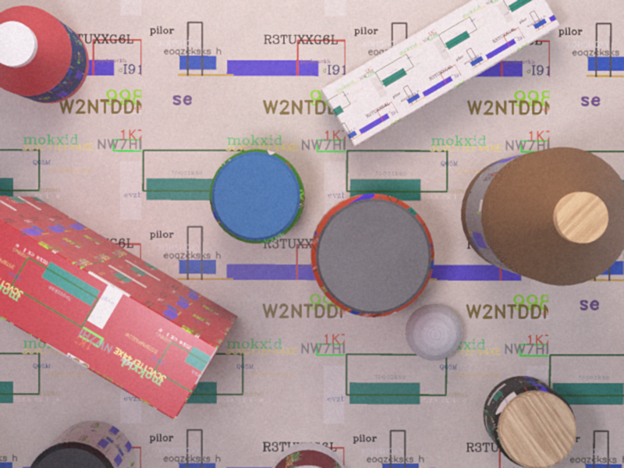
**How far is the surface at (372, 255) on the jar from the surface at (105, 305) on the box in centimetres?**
Roughly 23.7 centimeters.

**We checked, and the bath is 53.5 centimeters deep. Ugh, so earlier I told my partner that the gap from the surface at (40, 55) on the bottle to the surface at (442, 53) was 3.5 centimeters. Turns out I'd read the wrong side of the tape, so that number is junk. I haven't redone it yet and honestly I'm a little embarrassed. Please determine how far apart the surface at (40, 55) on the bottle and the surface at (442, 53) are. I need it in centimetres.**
Roughly 30.1 centimeters.

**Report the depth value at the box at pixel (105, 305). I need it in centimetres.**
Roughly 102 centimeters.

